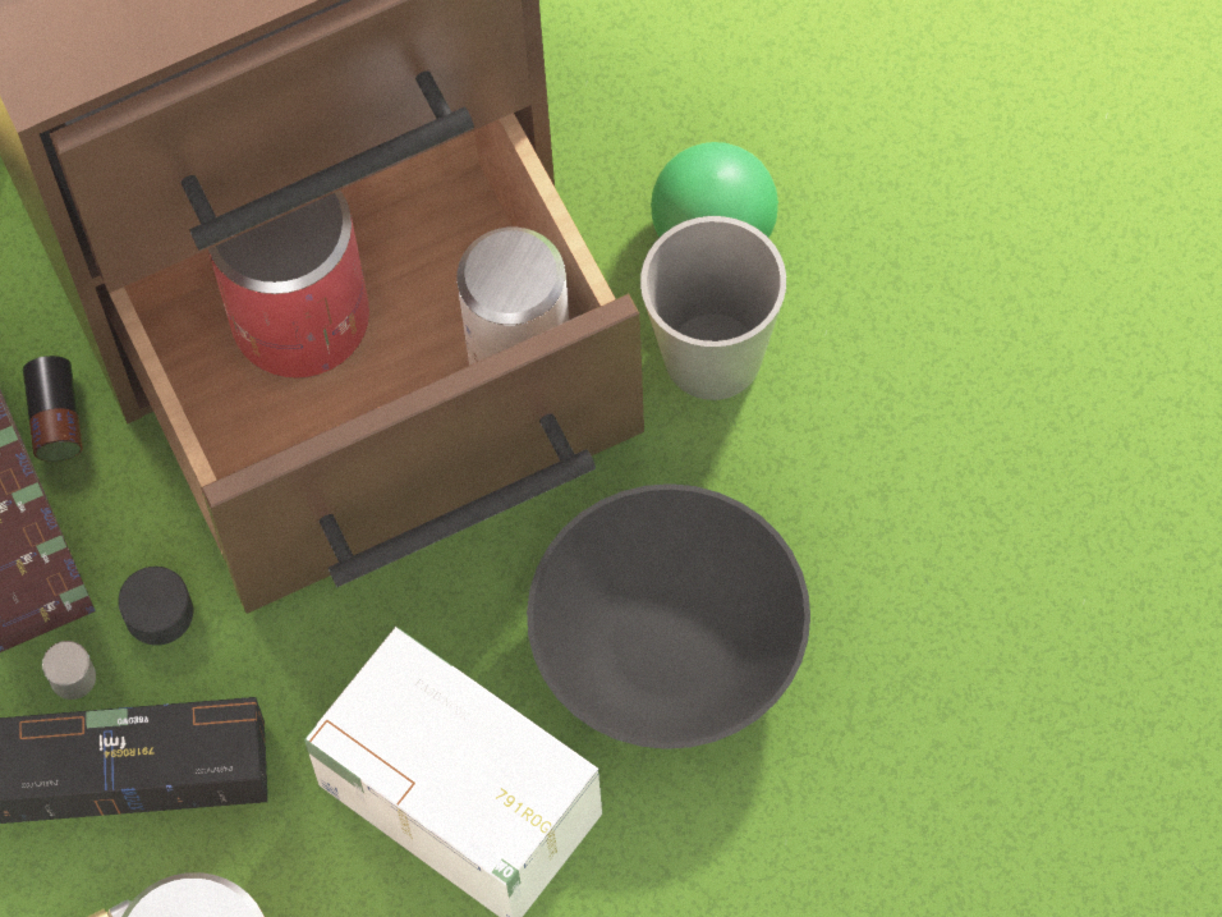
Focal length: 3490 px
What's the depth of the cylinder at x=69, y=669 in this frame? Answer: Roughly 1.77 meters.
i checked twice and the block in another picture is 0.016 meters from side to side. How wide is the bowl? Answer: I'd put it at 0.14 meters.
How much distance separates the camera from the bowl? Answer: I'd estimate 1.78 meters.
